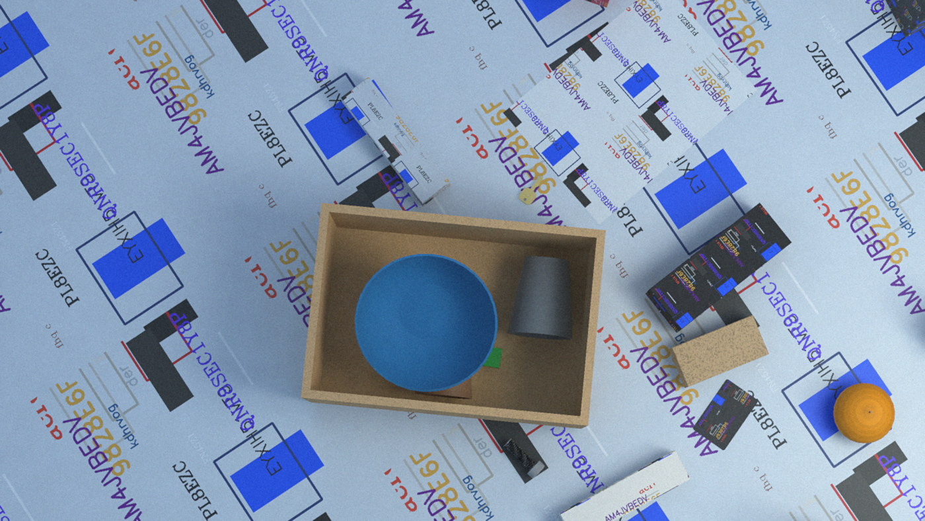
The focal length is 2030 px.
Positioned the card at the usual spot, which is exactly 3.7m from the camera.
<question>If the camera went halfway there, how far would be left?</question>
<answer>1.85m</answer>
